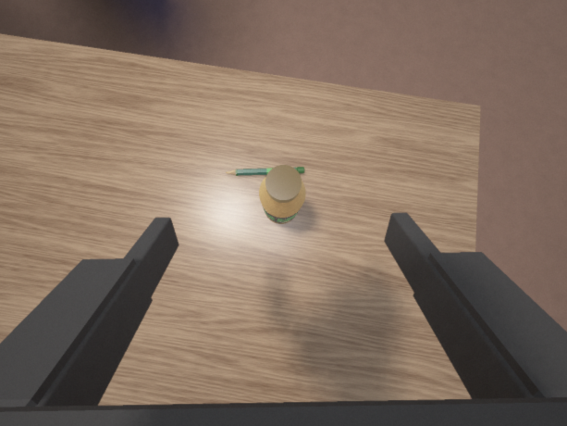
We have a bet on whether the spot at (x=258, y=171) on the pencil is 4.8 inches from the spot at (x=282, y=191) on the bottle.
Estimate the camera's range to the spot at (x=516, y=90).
Its depth is about 48 inches.
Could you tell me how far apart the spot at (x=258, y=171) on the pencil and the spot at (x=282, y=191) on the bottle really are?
roughly 5.5 inches
